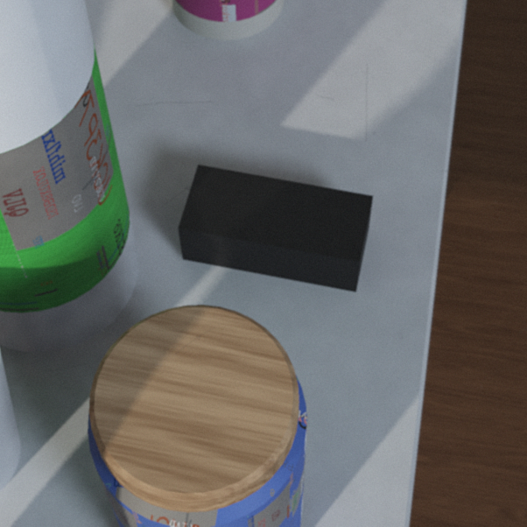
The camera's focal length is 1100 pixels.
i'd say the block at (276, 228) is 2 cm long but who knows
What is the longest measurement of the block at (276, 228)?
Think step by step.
Distance ≈ 51.4 cm
Edge pixels: (184, 210), (365, 244)
Apparent size = √((365 − 184)² + (244 − 210)²) = 184 px
Physical size = distance × apparent size / focal length = 51.4 × 184 / 1100 = 8.6 cm
